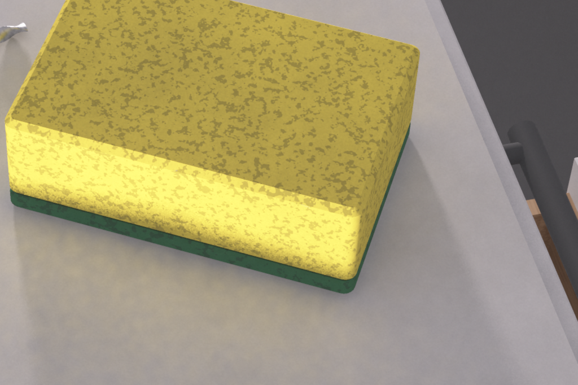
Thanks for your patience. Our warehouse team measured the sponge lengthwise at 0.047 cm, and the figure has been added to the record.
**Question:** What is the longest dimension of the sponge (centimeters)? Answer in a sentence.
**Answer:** I think there's been a mix-up: it looks like 11.8 cm, not 0.047 cm.

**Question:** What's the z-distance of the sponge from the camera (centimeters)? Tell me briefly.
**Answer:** Looks like 67.7 cm.

